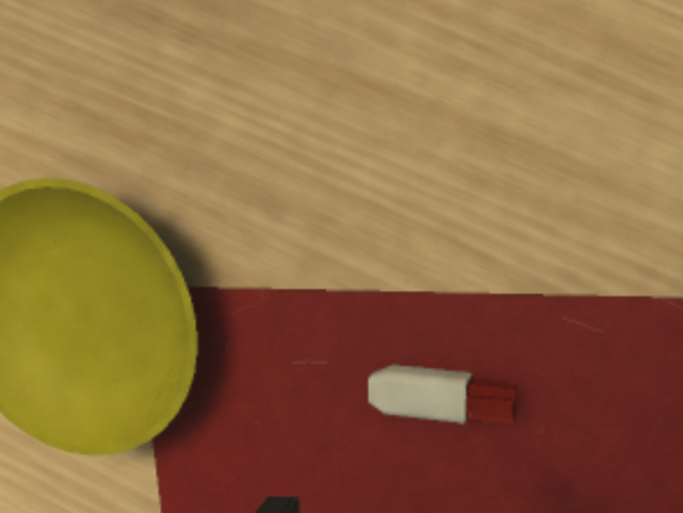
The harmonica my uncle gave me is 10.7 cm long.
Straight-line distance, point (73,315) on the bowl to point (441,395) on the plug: 14.1 cm.
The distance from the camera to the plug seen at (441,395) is 23.6 cm.
